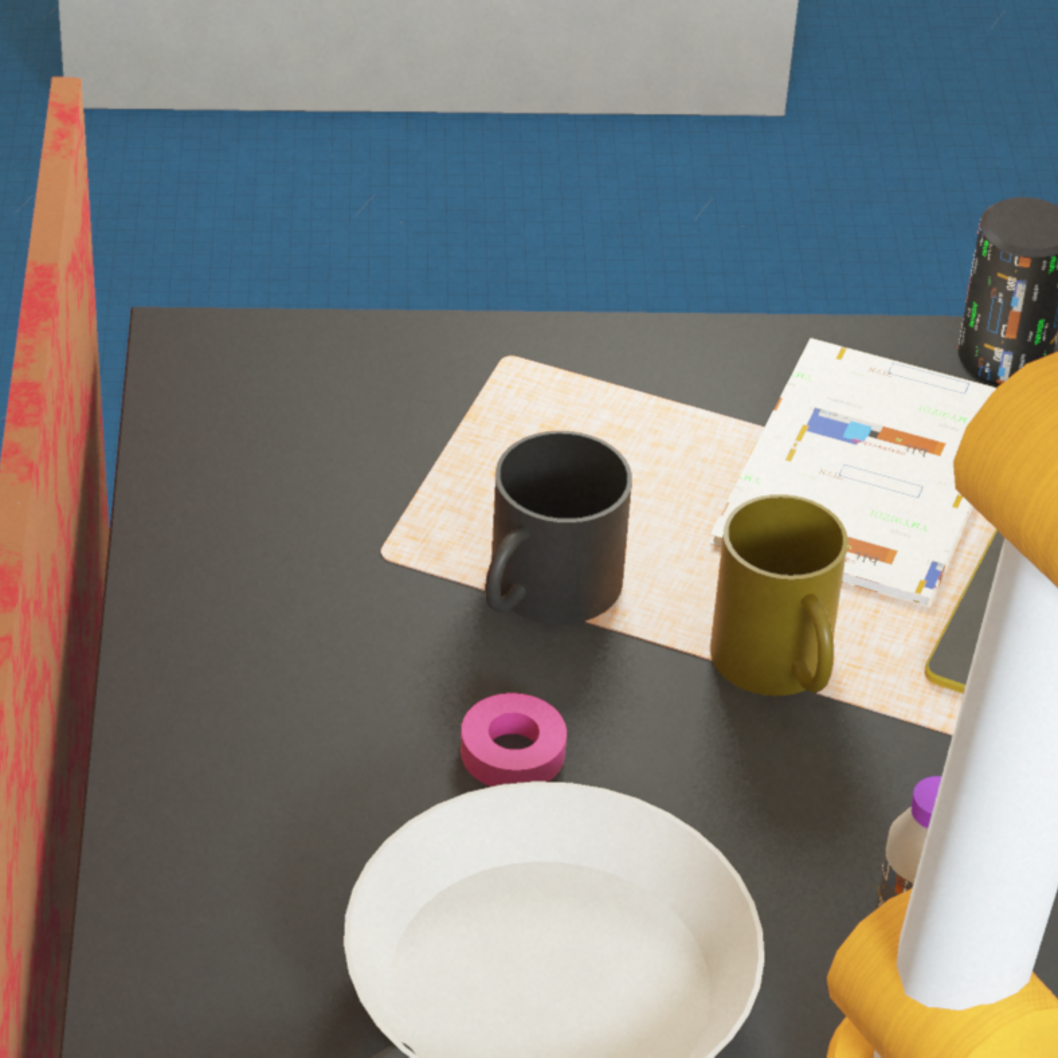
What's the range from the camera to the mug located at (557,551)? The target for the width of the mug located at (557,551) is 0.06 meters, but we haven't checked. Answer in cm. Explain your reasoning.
Physical span ≈ 8.6 cm
Opposite edges: (493, 521), (627, 533)
Span in pixels = √((627 − 493)² + (533 − 521)²) = 135 px
Focal length ≈ 3230 px
Depth = focal length × physical span / span in pixels = 3230 × 8.6 / 135 = 205.8 cm
